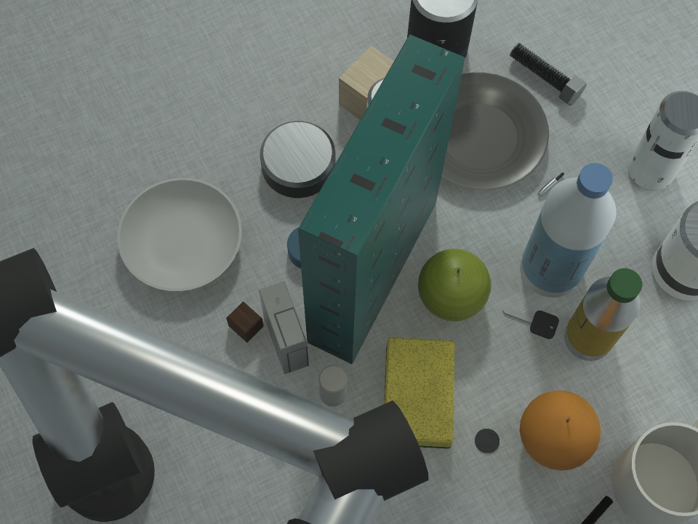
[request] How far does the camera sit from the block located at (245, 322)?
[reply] 109.9cm
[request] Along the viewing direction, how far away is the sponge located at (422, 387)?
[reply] 107.3cm
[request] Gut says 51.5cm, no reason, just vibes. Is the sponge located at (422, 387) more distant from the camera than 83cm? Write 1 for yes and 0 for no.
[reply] 1
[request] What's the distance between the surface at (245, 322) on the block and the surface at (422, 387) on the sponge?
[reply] 19.8cm
